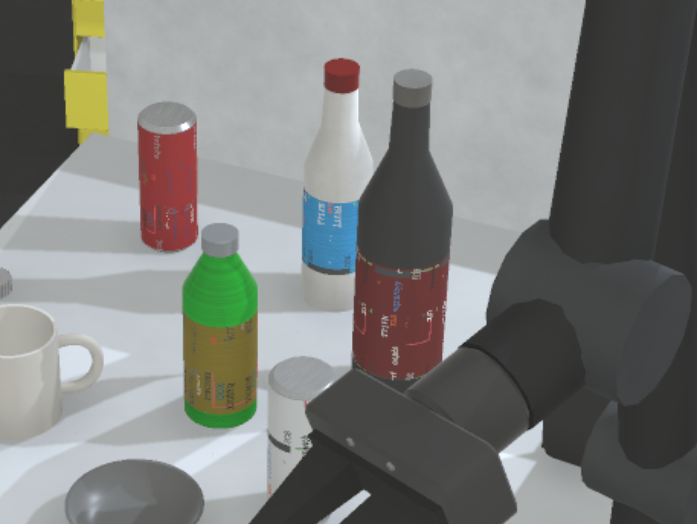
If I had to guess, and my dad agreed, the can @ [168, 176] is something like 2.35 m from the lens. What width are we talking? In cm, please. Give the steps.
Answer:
Depth ≈ 193.4 cm
Opposite edges: (140, 177), (196, 176)
Size in the image = √((196 − 140)² + (177 − 176)²) = 56 px
Focal length ≈ 2140 px
True size = depth × size in the image ÷ focal length = 193.4 × 56 ÷ 2140 = 5.1 cm
